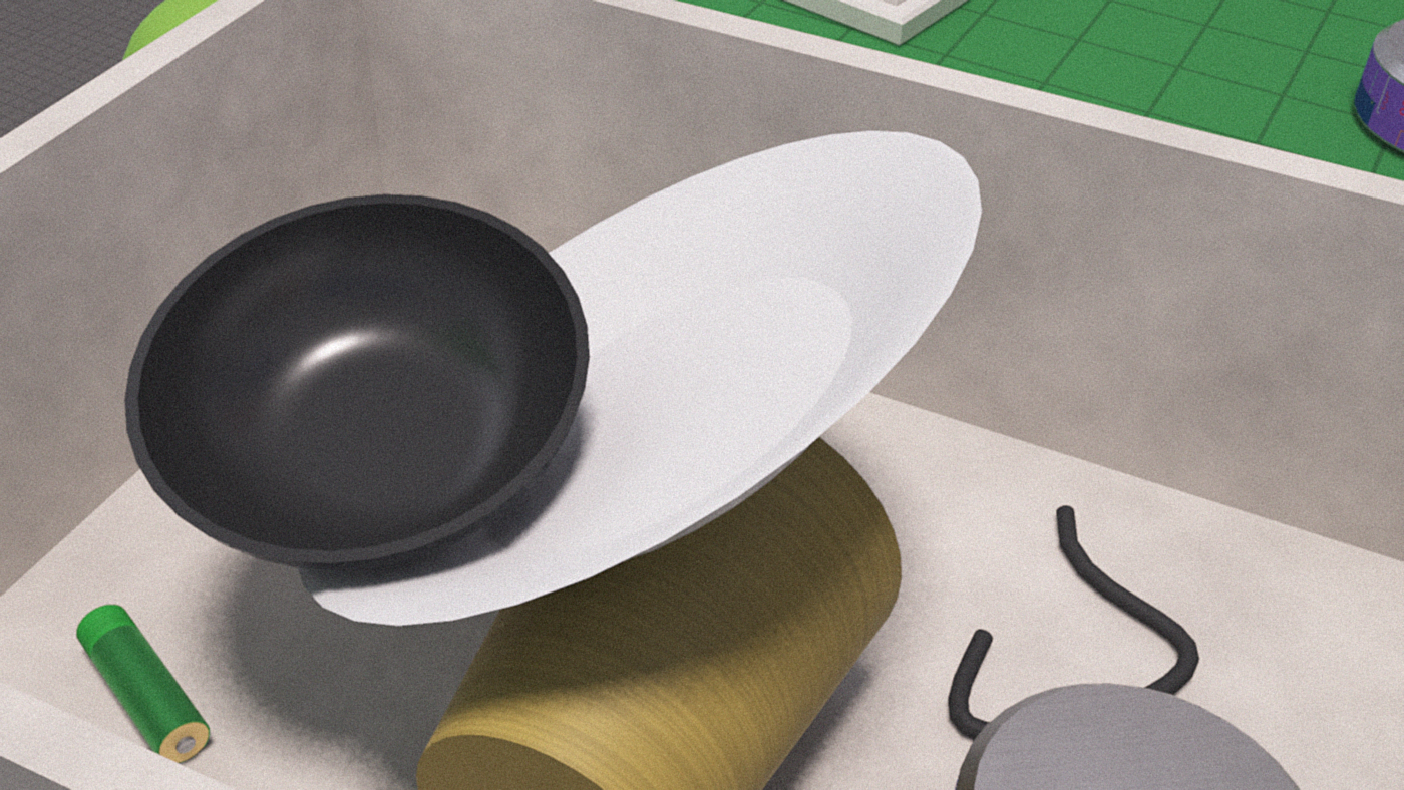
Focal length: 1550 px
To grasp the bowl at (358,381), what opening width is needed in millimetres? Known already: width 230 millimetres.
230 millimeters
